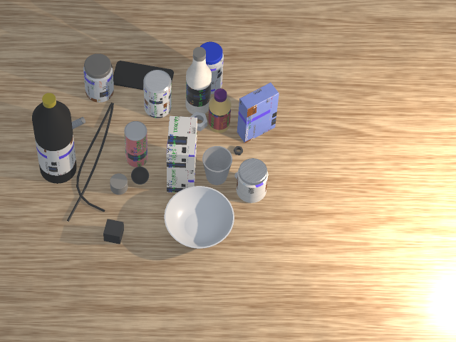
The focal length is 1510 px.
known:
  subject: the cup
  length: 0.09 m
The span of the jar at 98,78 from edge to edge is 0.07 m.
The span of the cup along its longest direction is 0.09 m.
